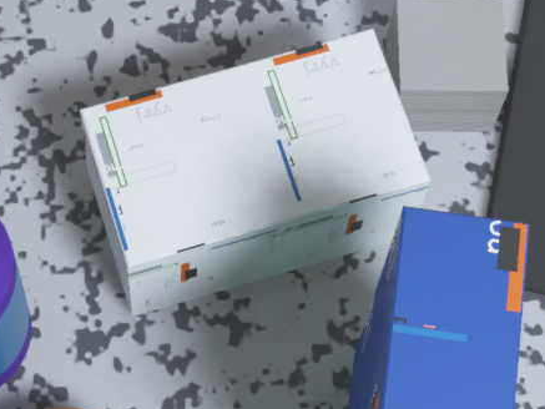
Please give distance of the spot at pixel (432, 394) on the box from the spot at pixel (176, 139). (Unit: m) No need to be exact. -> 0.18 m
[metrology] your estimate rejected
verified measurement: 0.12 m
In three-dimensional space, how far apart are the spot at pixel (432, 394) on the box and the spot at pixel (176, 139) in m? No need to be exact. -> 0.12 m
